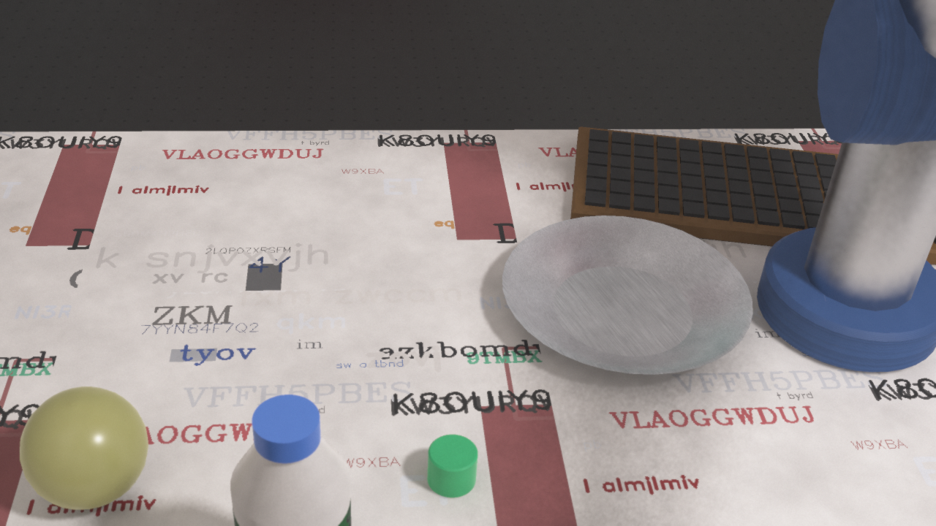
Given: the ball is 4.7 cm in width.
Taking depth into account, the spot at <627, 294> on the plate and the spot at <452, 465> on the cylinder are 16.1 cm apart.
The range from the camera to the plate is 56.3 cm.
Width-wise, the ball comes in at 4.7 cm.
